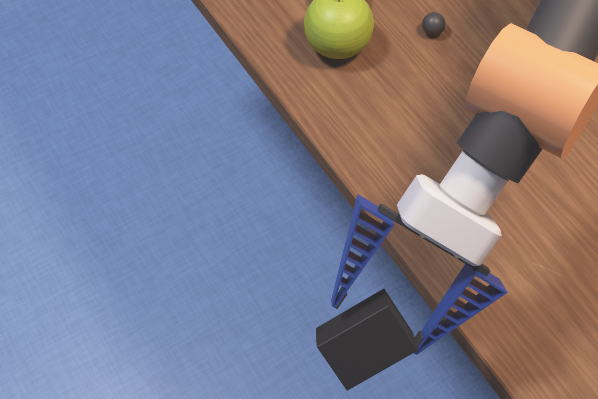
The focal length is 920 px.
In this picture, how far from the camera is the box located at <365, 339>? Close to 0.787 m.
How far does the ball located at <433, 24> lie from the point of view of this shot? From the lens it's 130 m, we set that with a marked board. I think there's been a mix-up: it looks like 1.076 m, not 130 m.
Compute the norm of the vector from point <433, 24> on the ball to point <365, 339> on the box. Close to 0.446 m.
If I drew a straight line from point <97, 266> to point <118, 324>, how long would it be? roughly 0.128 m
